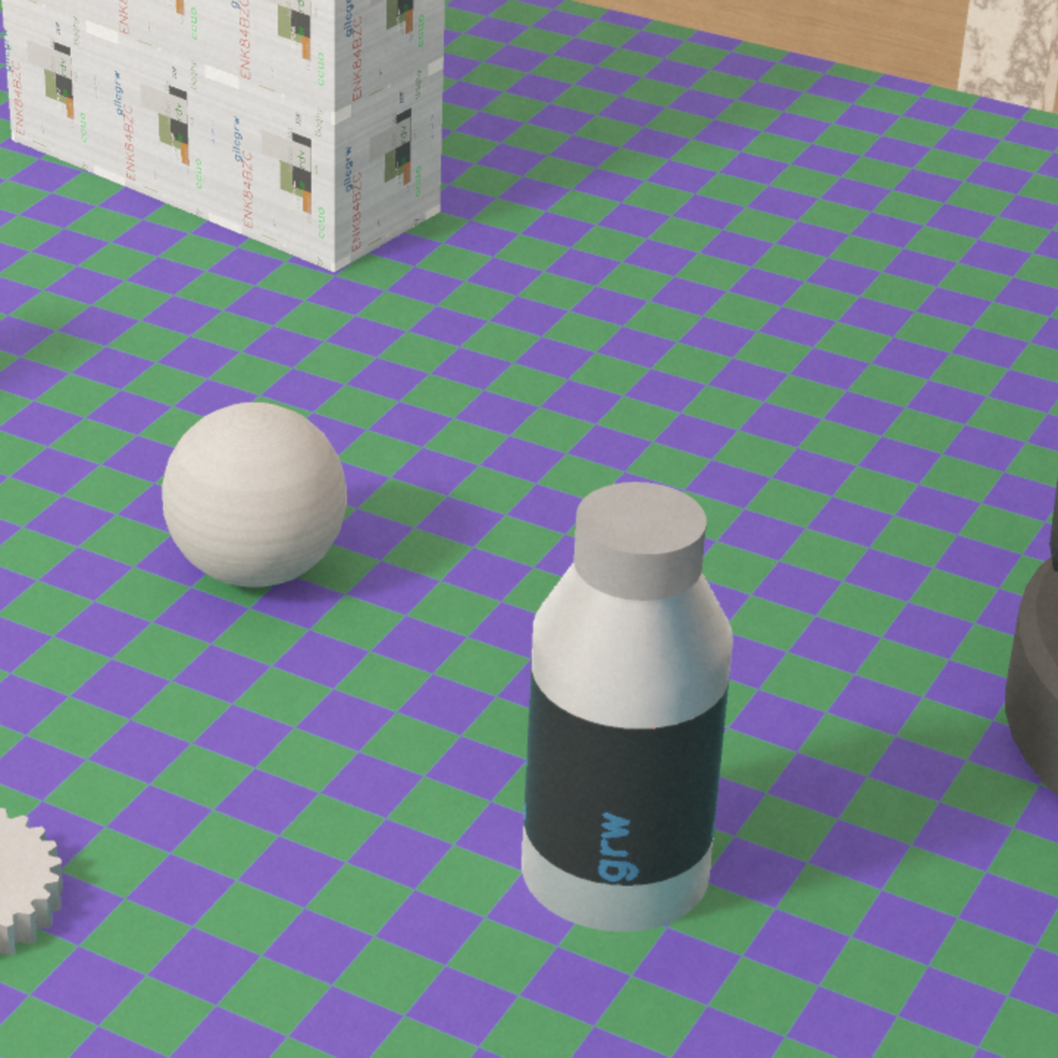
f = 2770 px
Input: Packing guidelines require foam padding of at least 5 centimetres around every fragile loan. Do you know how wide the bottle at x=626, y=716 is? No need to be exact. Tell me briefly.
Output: Width-wise, the bottle at x=626, y=716 comes in at 5 centimetres.
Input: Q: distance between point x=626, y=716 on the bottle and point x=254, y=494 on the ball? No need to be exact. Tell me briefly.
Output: Going straight from point x=626, y=716 on the bottle to point x=254, y=494 on the ball covers 16 centimetres.
